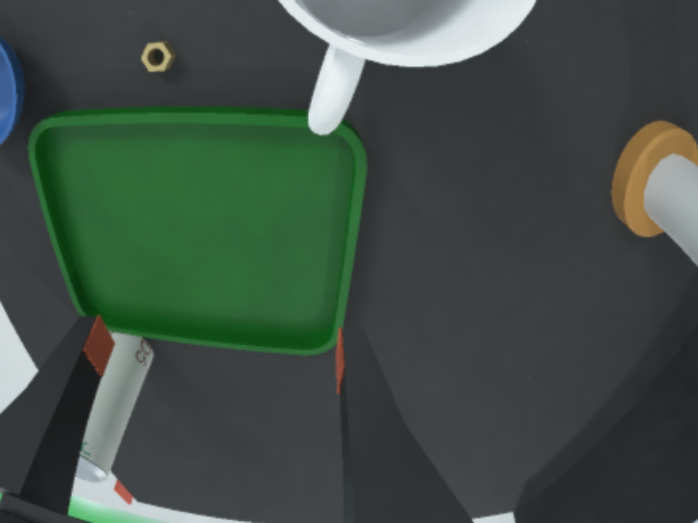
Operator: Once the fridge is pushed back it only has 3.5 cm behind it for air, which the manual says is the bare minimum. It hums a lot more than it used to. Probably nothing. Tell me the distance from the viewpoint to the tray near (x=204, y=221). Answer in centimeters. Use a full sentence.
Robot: Relative to the camera, the tray near (x=204, y=221) sits at a depth of 23.8 cm.
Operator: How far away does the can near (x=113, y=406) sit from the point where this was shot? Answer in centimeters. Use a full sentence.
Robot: The can near (x=113, y=406) sits 24 cm from the camera.
